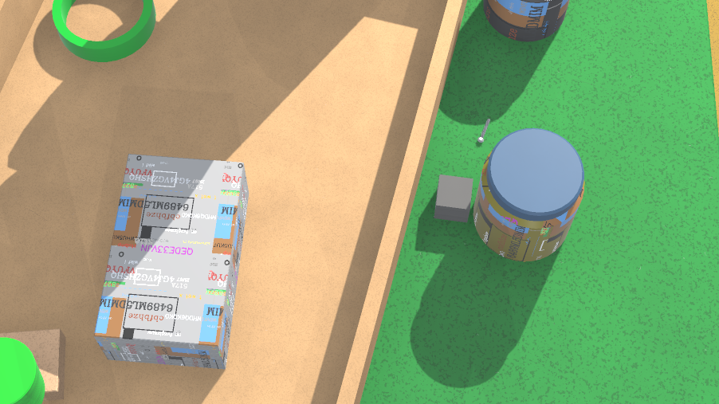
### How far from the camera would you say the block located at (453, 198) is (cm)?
Around 102.7 cm.

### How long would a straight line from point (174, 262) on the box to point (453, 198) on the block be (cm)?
Around 24 cm.

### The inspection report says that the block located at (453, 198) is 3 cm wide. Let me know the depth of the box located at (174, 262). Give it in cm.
101.9 cm.

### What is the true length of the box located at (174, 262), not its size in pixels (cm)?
17.7 cm end to end.

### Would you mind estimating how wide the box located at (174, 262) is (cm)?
11.1 cm wide.

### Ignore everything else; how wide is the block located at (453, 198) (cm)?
That's given as 3 cm.

